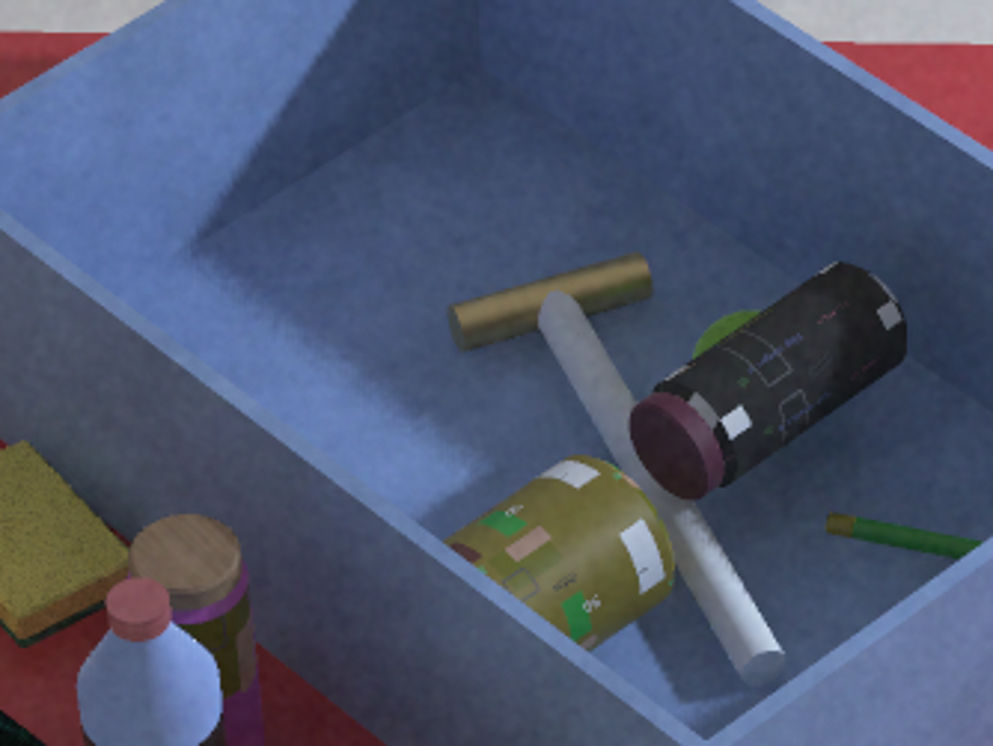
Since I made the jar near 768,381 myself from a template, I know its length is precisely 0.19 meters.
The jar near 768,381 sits 3.22 meters from the camera.
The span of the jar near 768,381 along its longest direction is 0.19 meters.
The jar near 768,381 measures 0.07 meters across.
